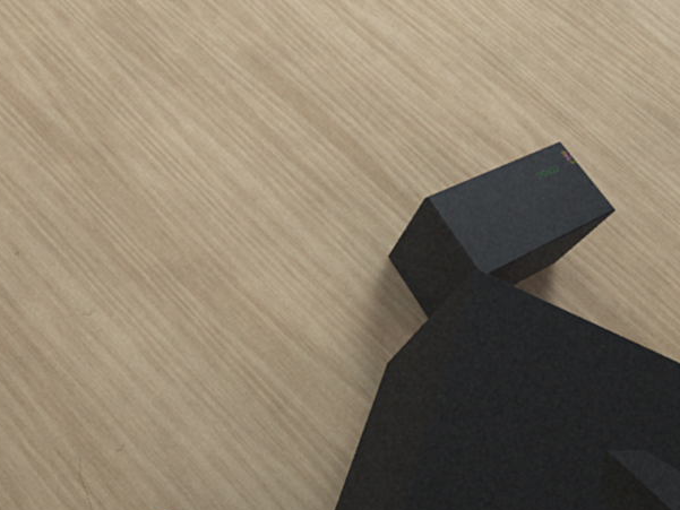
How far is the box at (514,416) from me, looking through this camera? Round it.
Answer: about 16cm
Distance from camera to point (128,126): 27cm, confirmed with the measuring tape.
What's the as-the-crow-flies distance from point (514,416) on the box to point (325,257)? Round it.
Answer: about 12cm
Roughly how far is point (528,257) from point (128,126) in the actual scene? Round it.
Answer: about 18cm
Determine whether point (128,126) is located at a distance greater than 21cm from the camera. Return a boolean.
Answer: true
